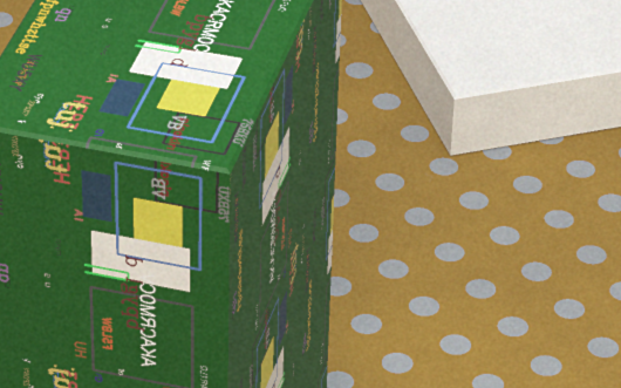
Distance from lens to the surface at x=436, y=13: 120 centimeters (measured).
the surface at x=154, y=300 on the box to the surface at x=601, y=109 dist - 40.3 centimeters
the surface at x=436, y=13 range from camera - 120 centimeters
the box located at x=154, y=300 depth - 81.9 centimeters
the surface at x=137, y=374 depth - 83.8 centimeters
